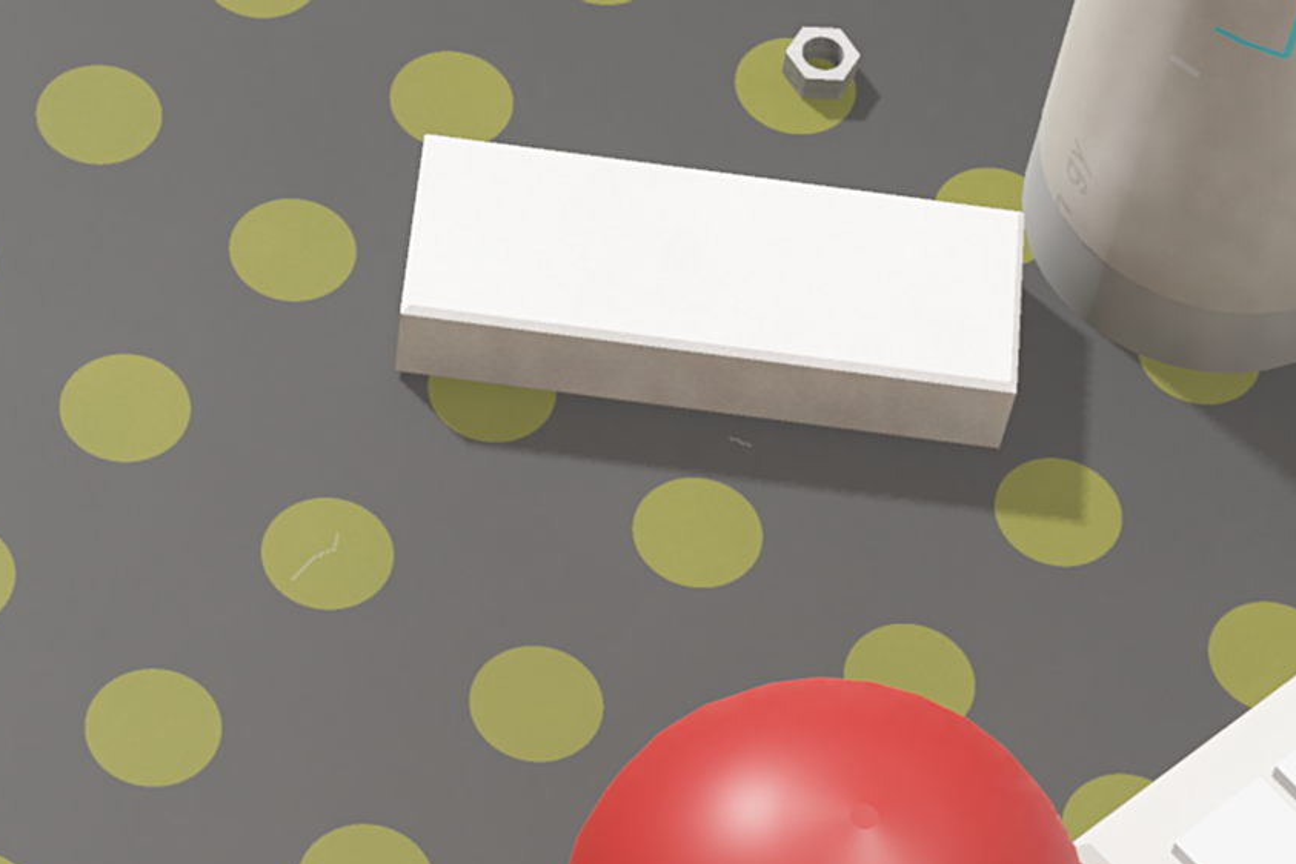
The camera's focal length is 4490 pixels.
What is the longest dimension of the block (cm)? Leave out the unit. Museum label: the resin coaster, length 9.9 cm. 8.6
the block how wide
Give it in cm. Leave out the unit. 3.4
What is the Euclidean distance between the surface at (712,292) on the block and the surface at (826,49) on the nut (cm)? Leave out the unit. 6.1
